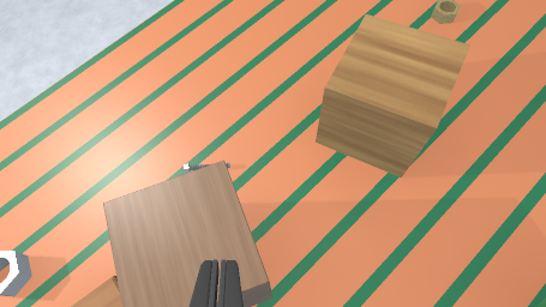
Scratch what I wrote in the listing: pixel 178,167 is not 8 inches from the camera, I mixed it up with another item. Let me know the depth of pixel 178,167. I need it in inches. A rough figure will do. Approximately 7 inches.
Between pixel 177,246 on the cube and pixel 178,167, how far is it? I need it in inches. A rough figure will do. I'd say 3 inches.
